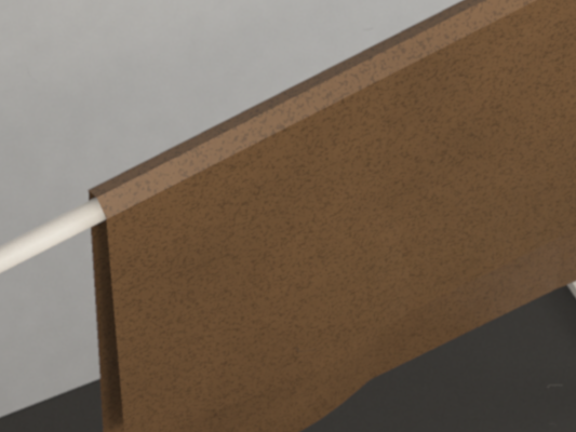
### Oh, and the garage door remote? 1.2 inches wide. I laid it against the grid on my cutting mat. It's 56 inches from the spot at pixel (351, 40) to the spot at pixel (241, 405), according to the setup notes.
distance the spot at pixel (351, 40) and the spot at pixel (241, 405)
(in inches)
56 inches.

